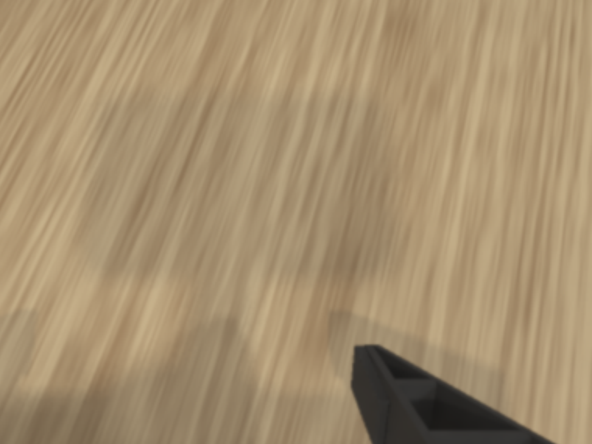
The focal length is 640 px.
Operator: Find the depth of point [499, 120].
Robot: 8.8 inches
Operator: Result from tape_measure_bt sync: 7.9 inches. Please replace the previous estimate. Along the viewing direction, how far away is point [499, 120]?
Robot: 7.9 inches
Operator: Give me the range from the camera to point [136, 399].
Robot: 5.9 inches
